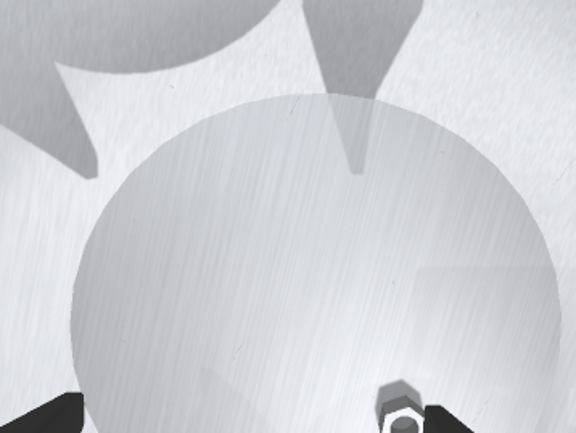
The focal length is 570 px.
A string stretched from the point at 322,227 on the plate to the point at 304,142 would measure 26 mm.
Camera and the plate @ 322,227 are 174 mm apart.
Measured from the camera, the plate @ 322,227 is 174 mm away.
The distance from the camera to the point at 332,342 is 183 mm.
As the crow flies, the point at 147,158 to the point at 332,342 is 81 mm.
